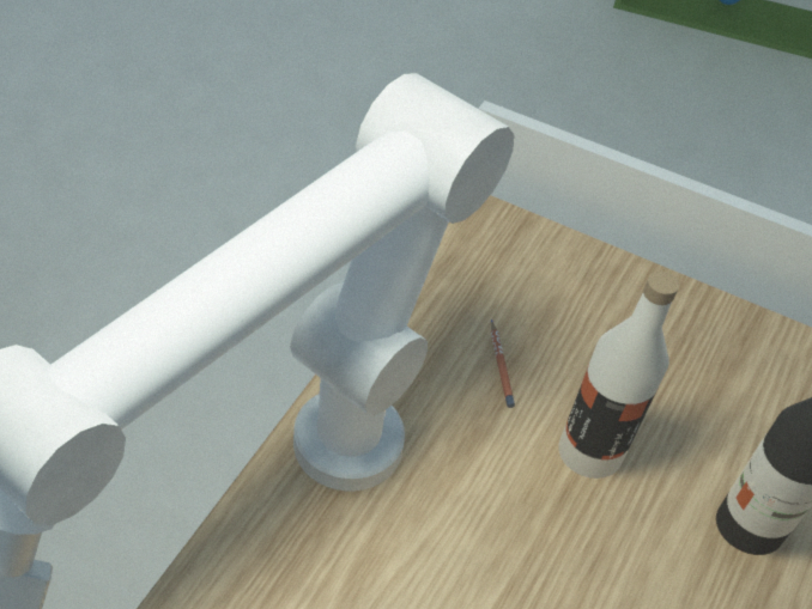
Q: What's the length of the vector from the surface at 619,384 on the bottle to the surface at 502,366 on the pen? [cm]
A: 24 cm.
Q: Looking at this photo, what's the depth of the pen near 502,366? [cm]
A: 139 cm.
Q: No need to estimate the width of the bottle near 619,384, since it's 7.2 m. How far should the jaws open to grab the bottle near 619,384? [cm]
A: About 7.2 cm, going by the photo. Is 7.2 m a typo?
